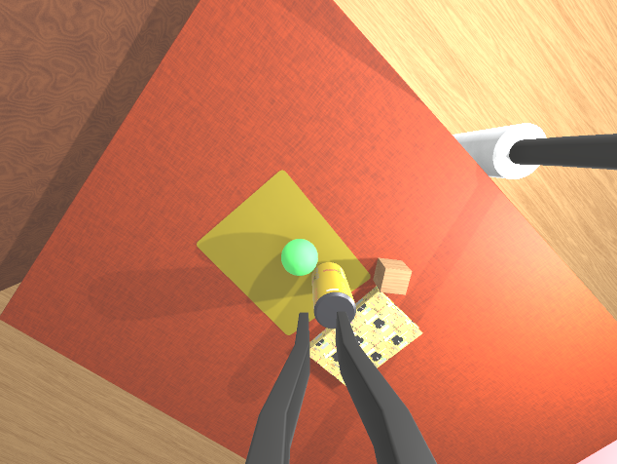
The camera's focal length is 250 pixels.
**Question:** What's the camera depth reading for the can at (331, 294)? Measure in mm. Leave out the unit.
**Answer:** 374

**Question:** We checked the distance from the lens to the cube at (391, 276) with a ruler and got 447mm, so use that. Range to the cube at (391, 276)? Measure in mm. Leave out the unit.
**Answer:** 447

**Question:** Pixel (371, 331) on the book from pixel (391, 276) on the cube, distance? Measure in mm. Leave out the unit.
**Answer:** 146

